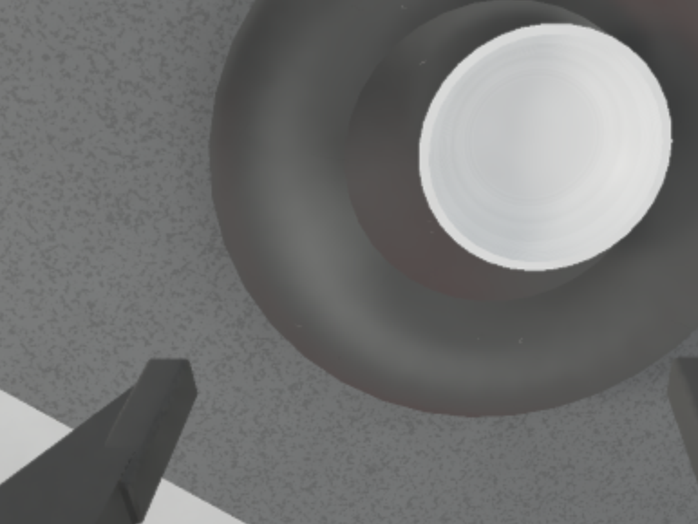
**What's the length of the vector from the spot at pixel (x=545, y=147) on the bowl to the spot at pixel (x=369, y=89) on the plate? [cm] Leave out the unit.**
6

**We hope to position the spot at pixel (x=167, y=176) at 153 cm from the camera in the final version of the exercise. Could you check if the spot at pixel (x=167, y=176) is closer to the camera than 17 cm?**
no

